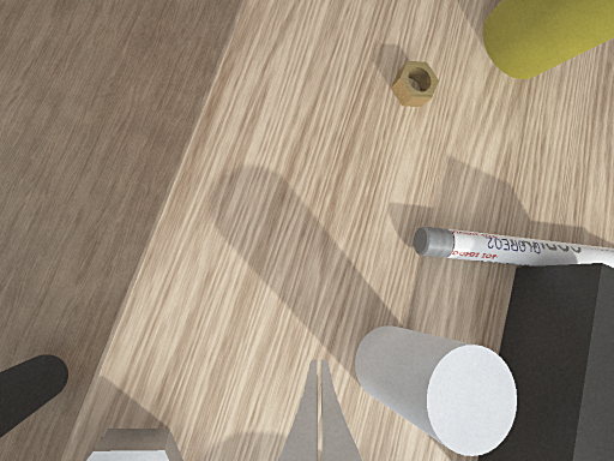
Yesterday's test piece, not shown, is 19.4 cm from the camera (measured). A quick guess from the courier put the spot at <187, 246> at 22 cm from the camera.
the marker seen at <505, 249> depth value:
18.5 cm.
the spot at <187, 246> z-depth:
16 cm.
